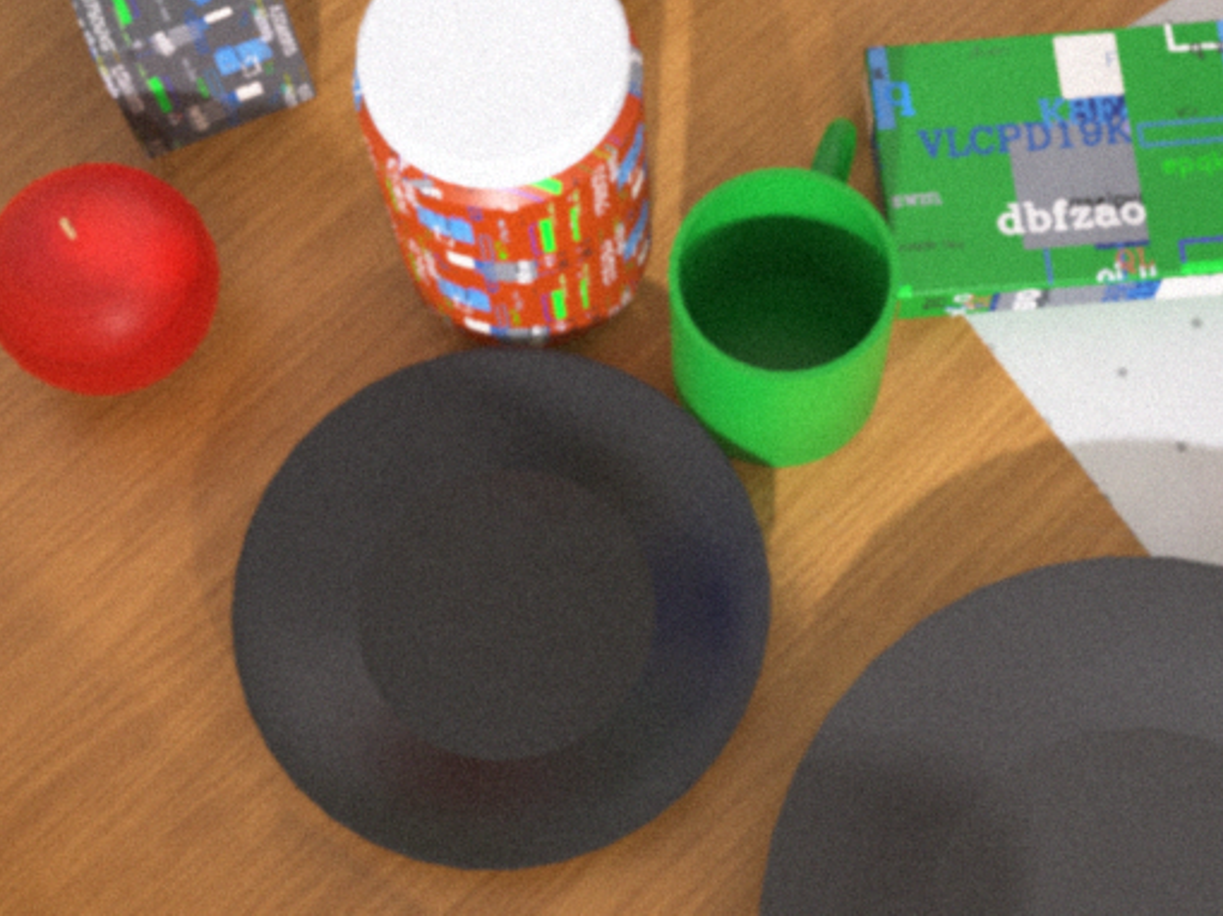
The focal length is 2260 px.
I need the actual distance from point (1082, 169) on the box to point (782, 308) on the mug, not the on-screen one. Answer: 116 mm
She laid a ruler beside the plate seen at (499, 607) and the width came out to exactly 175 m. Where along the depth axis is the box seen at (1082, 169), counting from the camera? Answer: 794 mm
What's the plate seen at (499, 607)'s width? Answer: 175 m can't be right. It looks like about 175 mm.
